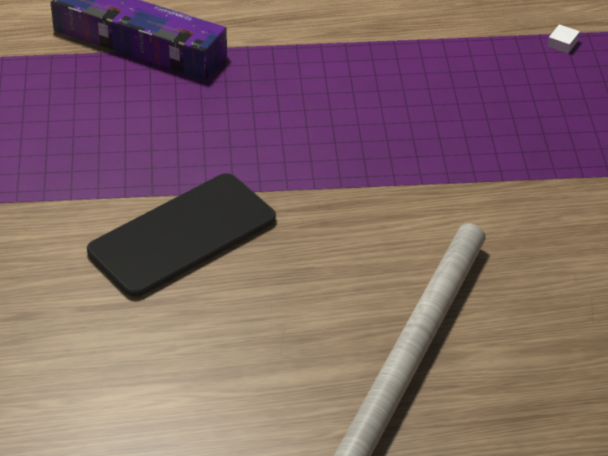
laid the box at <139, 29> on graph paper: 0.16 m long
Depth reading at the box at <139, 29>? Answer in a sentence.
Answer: That's 1.34 m.
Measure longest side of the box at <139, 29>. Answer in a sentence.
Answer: I'll go with the given 0.16 m.
